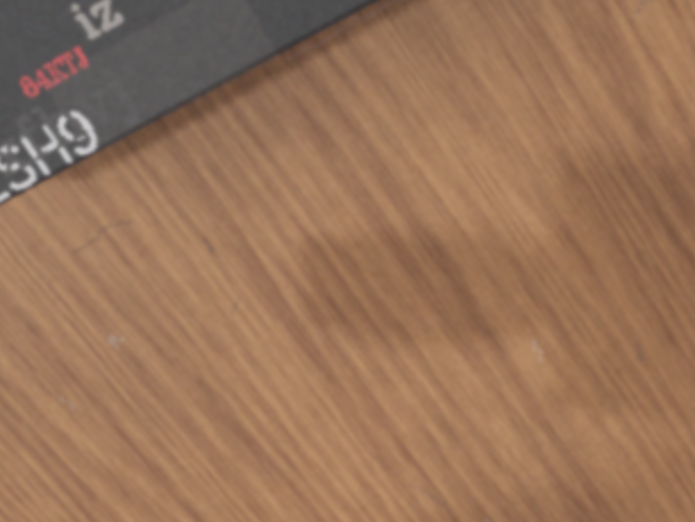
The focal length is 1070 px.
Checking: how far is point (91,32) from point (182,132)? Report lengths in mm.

59 mm

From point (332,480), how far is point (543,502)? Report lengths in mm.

45 mm

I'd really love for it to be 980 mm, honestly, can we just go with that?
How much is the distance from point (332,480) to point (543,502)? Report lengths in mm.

45 mm

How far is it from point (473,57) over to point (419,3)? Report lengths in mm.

14 mm

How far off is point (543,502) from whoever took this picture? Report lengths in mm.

227 mm

